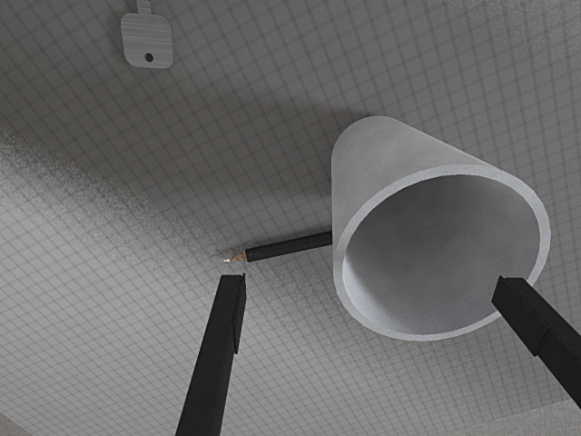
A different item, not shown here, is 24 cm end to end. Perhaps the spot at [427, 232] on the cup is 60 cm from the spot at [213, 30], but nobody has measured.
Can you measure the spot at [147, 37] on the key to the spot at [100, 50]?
2.5 cm
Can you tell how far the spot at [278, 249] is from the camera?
22 cm
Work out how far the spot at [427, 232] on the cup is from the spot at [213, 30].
13.6 cm
